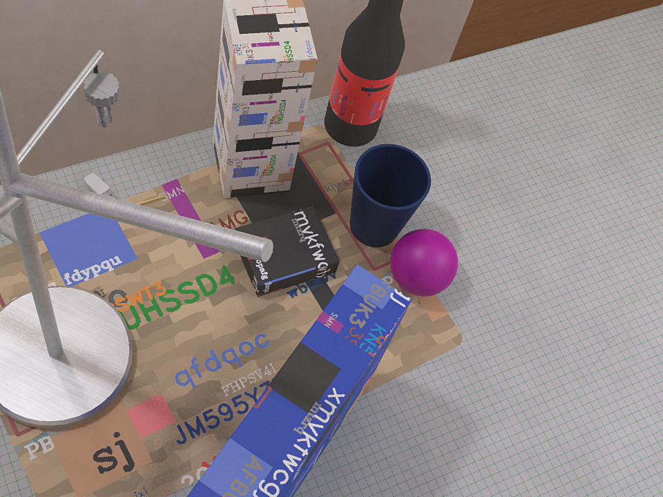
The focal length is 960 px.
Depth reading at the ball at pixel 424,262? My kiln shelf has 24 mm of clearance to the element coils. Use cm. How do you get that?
Real size ≈ 6.4 cm
Edge pixels: (390, 262), (457, 262)
Size in pixels = 457 − 390 = 67 px
Depth = focal length × real size ÷ size in pixels = 960 × 6.4 ÷ 67 = 91.7 cm
